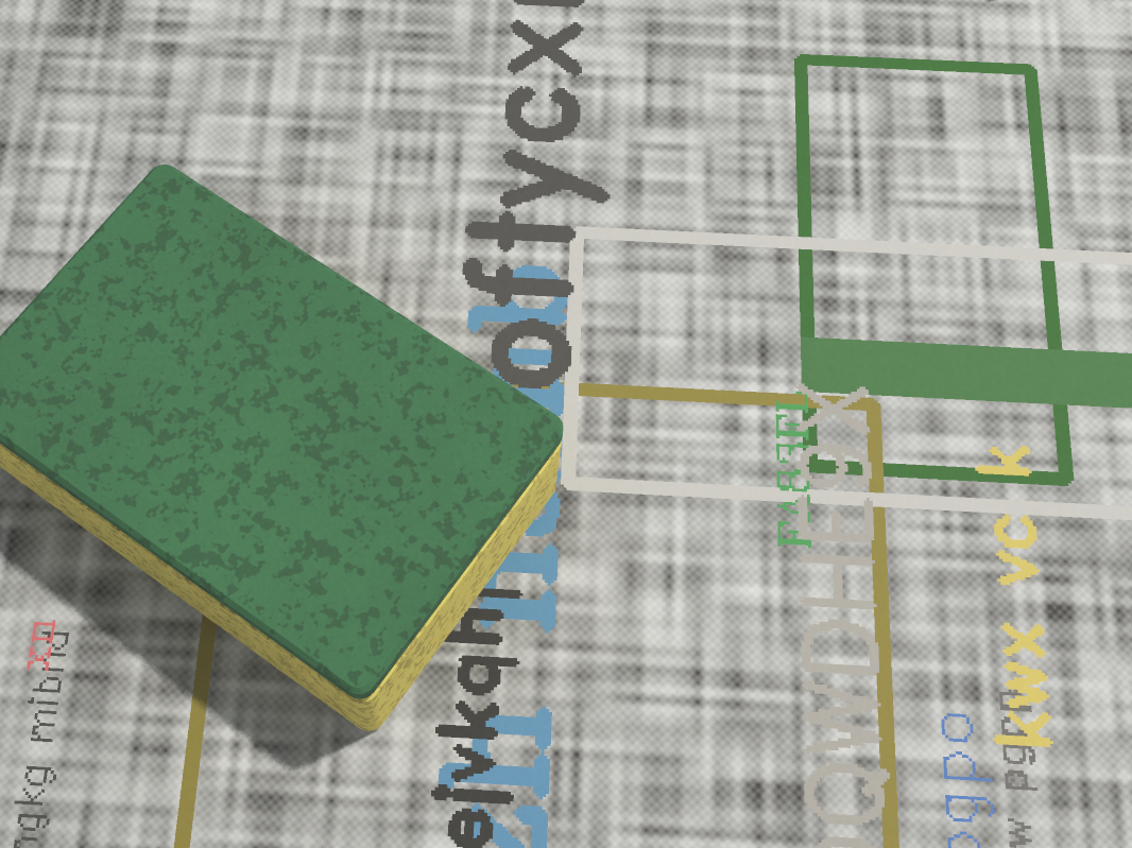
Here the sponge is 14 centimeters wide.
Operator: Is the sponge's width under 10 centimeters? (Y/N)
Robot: N
